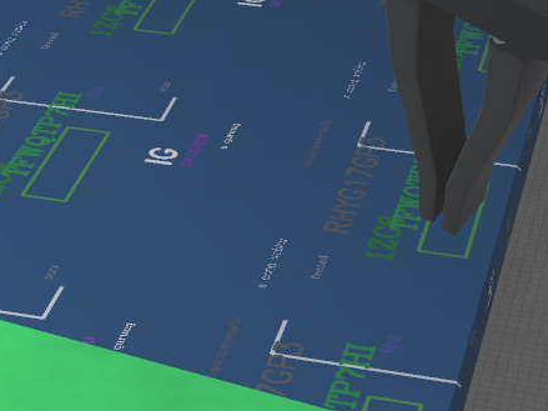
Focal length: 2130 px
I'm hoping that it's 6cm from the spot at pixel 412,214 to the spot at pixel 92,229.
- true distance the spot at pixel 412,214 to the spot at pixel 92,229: 15cm
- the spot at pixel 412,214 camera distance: 103cm
